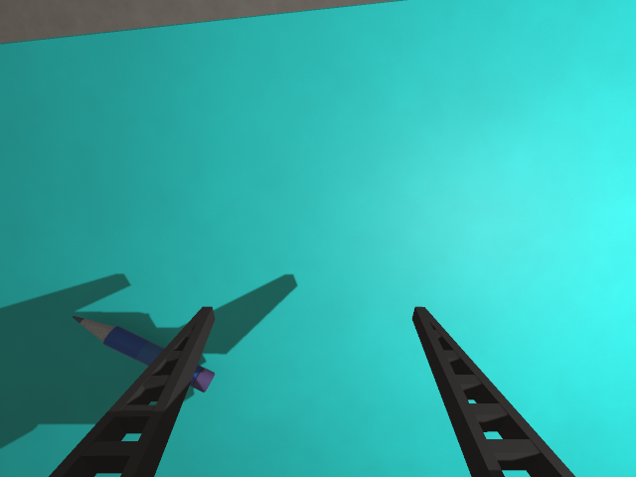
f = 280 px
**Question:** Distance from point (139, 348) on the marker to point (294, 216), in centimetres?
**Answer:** 14.3 cm

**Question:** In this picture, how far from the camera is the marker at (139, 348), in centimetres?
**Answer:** 19.8 cm

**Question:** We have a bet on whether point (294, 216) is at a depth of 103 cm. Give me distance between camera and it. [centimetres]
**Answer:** 19.9 cm

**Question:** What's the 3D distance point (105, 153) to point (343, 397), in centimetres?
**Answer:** 24.5 cm

